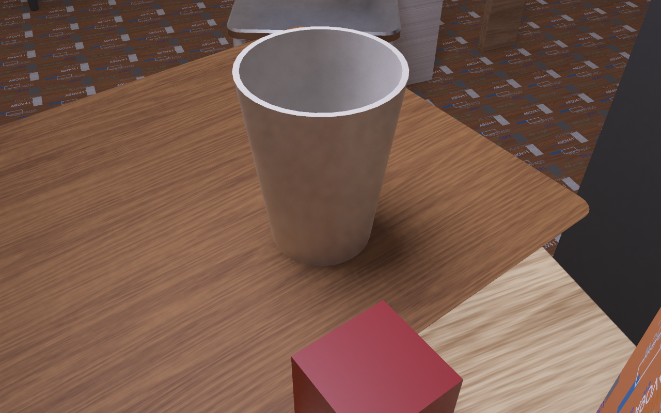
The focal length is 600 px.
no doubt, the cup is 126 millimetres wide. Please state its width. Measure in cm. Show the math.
Actual size = 12.6 cm (as stated)
There's nothing to calculate: the width is 12.6 cm.
